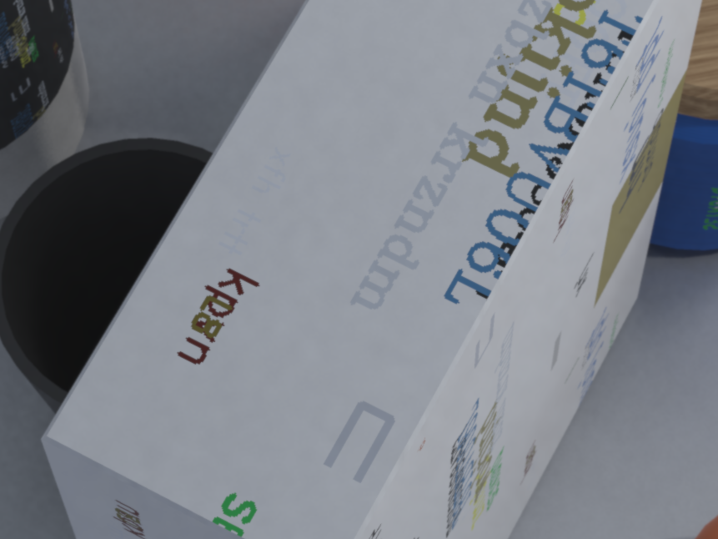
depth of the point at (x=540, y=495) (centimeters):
76.1
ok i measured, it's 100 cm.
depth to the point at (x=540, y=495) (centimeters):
100
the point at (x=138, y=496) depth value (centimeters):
69.4
